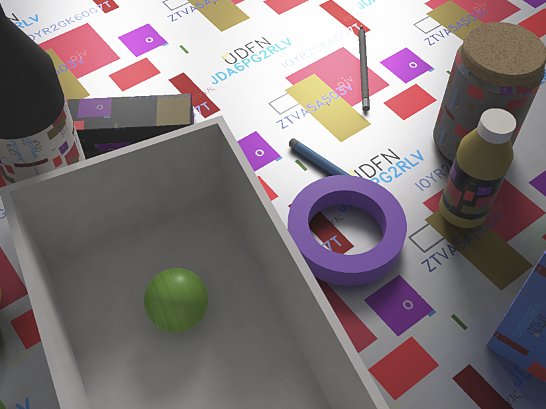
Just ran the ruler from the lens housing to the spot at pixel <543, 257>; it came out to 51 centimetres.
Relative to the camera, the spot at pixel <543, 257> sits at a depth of 51 centimetres.
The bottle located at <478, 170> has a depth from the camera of 64 centimetres.
